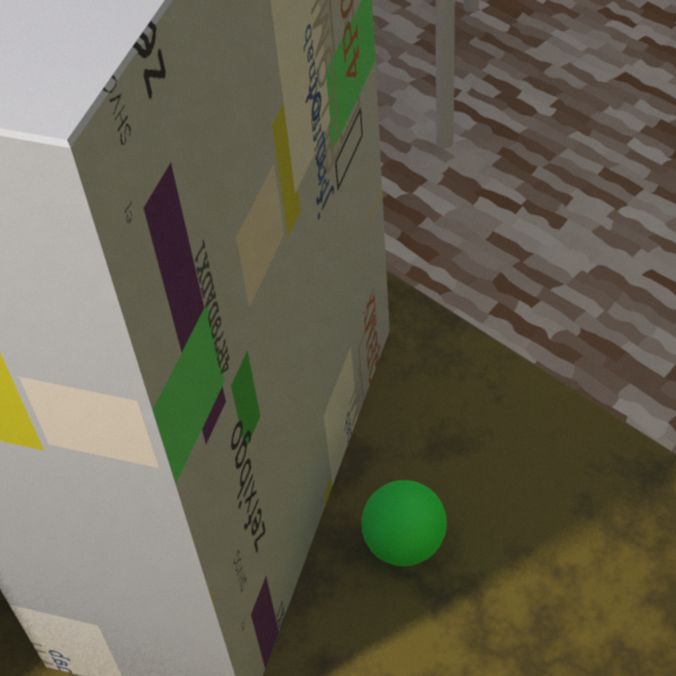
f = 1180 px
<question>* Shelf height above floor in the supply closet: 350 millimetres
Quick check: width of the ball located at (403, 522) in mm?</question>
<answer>26 millimetres.</answer>
